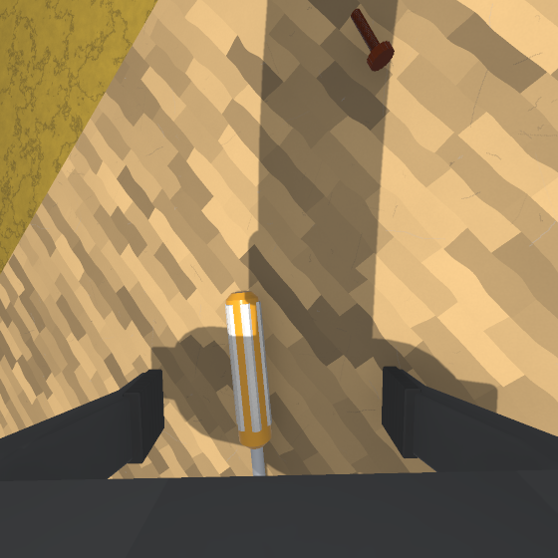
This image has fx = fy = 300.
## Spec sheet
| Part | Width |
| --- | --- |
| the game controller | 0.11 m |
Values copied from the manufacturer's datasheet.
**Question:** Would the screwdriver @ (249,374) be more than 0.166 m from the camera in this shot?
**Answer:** no

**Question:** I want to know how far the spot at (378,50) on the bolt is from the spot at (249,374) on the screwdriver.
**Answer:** about 0.138 m

